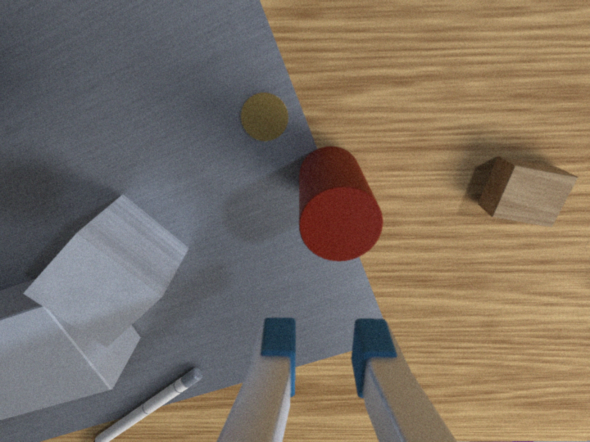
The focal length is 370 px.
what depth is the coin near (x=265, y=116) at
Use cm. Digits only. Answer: 18.6
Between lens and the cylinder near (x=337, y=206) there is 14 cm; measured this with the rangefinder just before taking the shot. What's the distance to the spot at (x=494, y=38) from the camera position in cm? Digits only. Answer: 17
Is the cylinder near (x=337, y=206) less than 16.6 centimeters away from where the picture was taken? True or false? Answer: true
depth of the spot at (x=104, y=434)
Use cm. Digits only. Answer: 28
